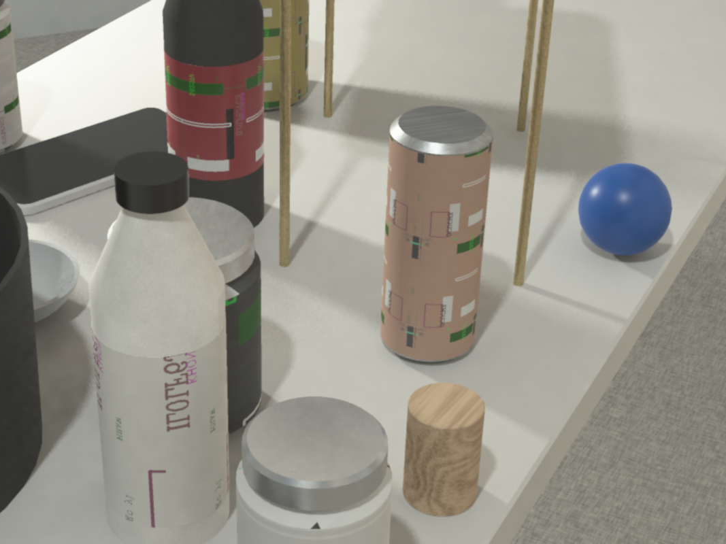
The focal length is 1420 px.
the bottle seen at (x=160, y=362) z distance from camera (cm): 59
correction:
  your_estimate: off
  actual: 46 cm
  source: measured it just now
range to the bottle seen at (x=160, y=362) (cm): 46
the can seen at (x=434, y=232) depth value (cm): 57
